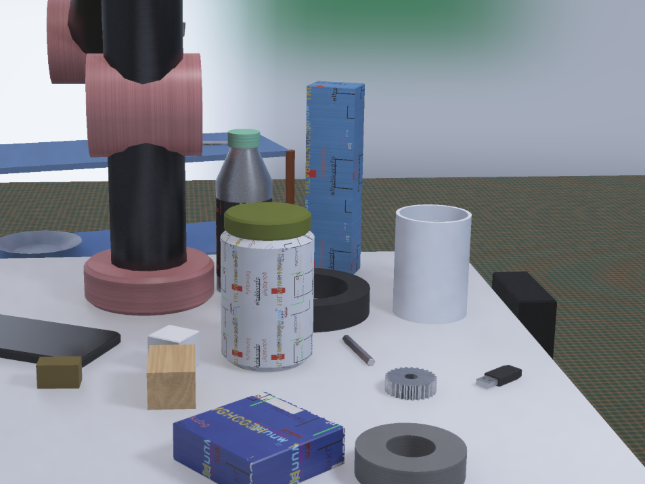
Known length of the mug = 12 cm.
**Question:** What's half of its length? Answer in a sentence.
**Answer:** It works out to 6 cm.

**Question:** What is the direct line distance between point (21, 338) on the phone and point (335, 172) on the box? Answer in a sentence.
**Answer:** The distance from point (21, 338) on the phone to point (335, 172) on the box is 36.7 cm.

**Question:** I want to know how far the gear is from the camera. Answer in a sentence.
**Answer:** Measured from the camera, the gear is 90.7 cm away.

